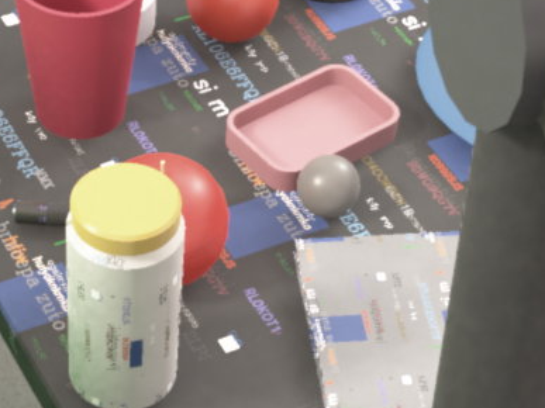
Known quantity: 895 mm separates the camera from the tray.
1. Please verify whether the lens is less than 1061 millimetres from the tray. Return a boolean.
True
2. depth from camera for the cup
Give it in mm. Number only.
828
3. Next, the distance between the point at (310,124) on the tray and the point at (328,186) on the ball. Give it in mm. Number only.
78
